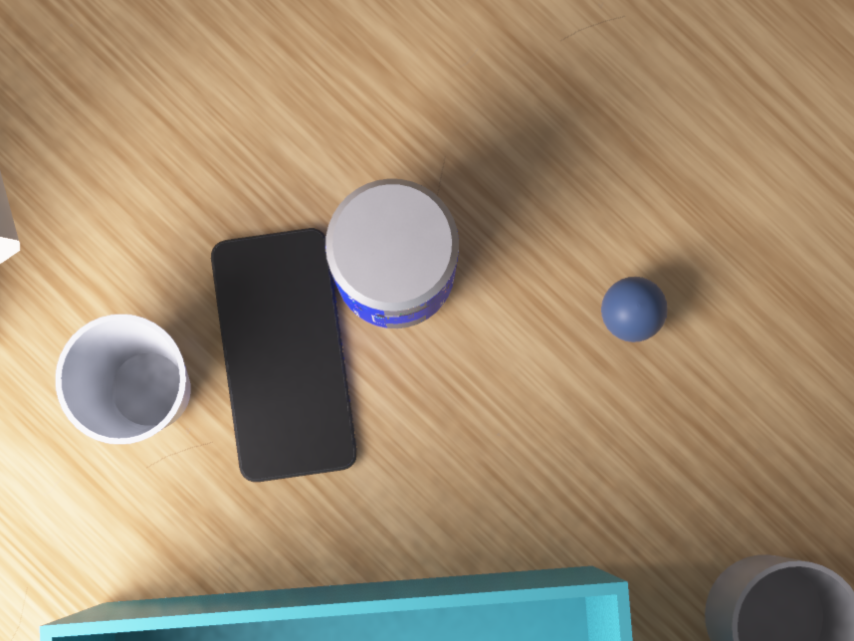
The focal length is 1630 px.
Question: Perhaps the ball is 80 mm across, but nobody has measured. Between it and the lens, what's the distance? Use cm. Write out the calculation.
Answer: True size ≈ 3.9 cm
Endpoints: (611, 286), (657, 332)
Apparent size = sqrt((657 - 611)^2 + (332 - 286)^2) = 65 px
Distance from the camera = focal length * true size / apparent size = 1630 * 3.9 / 65 = 97.8 cm
